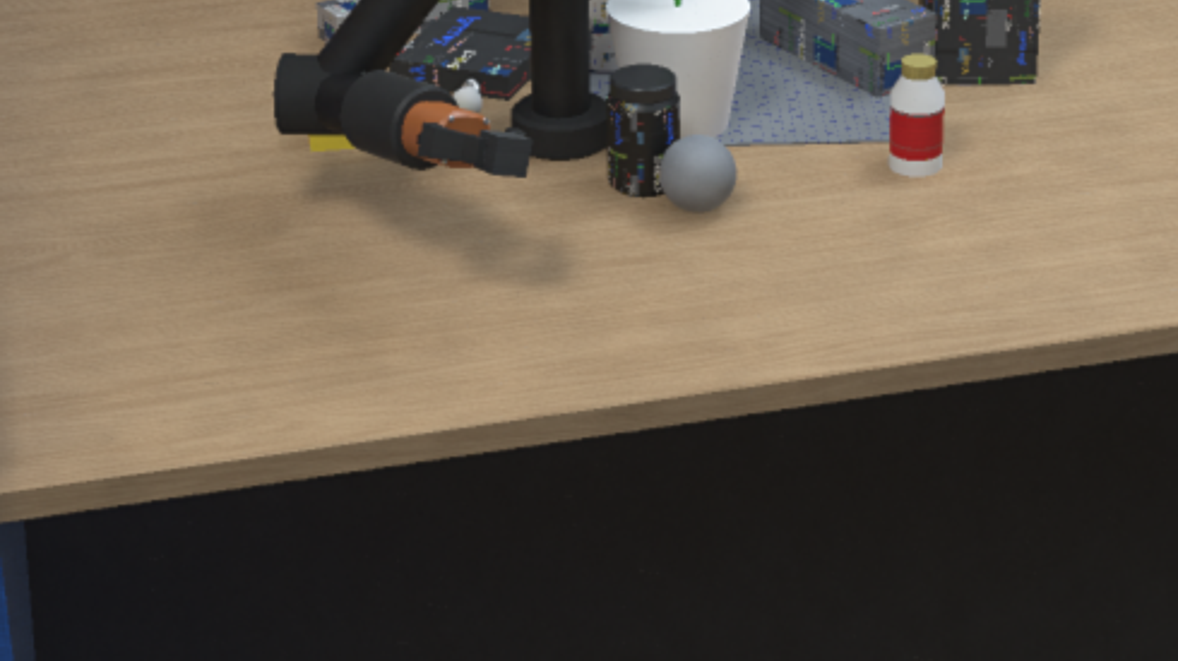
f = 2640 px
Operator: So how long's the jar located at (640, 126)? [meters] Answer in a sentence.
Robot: The true length of the jar located at (640, 126), not its pixel size, is 0.11 meters.
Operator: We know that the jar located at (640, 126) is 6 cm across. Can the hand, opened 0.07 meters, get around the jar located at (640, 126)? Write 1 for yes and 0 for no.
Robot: 1
